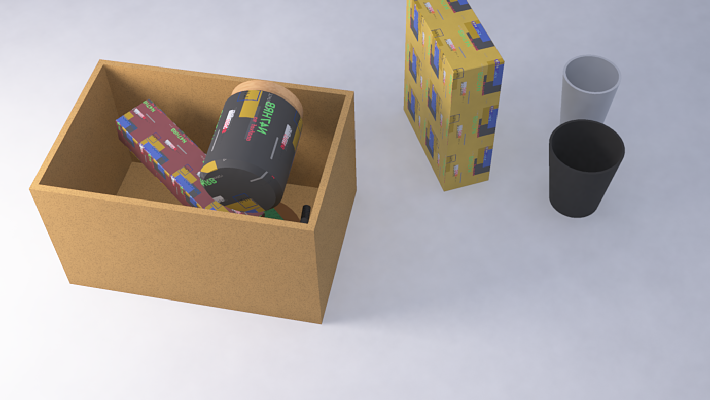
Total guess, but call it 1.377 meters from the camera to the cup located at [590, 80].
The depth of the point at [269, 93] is 1.011 meters.
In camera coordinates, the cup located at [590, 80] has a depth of 1.211 meters.
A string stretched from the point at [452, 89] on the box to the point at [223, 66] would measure 0.417 meters.
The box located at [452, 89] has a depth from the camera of 1.054 meters.
